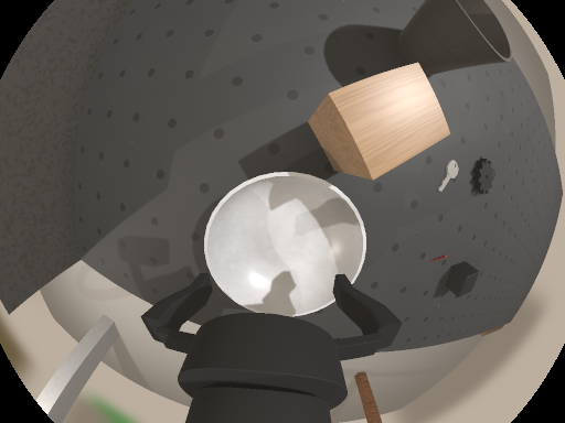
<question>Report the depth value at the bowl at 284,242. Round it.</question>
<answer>About 19 cm.</answer>
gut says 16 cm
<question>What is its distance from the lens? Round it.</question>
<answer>The camera is 19 cm from the bowl at 284,242.</answer>
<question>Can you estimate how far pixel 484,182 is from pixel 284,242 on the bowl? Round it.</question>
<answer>Estimated: 29 cm.</answer>
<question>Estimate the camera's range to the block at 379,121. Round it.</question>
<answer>About 9 cm.</answer>
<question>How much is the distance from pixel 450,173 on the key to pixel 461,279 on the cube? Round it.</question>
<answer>Close to 15 cm.</answer>
